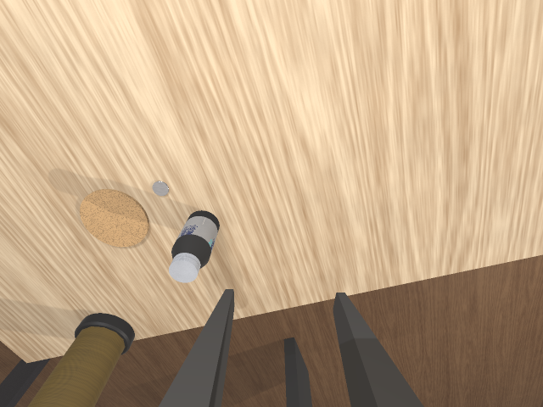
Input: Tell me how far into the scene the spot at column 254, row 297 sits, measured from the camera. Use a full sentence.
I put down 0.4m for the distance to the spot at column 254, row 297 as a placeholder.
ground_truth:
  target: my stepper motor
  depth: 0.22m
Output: The scene depth at the spot at column 254, row 297 is 0.43m.
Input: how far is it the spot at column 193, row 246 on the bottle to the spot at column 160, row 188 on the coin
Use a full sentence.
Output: In the real scene, the spot at column 193, row 246 on the bottle and the spot at column 160, row 188 on the coin are separated by 0.1m, point to point.
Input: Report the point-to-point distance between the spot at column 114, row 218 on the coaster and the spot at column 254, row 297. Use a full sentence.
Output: The distance from the spot at column 114, row 218 on the coaster to the spot at column 254, row 297 is 0.23m.
